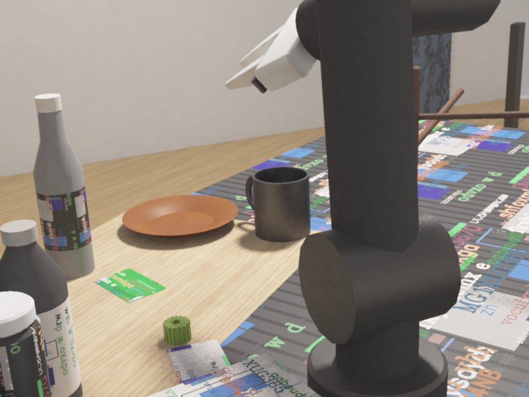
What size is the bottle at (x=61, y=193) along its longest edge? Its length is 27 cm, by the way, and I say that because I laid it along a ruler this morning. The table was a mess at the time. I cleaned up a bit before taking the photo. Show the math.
Real size ≈ 27.0 cm (from the question)
No estimate is needed, so the answer is 27.0 cm.
